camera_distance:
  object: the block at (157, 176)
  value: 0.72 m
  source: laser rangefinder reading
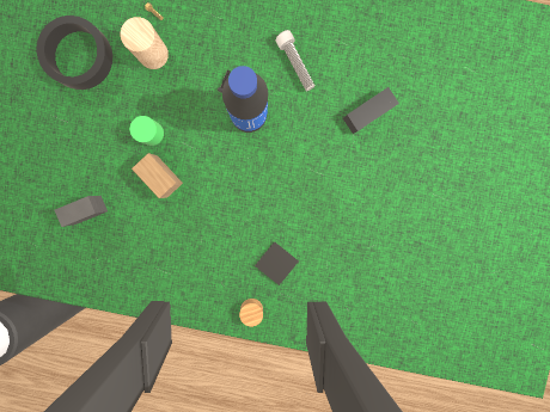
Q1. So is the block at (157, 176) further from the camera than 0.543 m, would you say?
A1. Yes

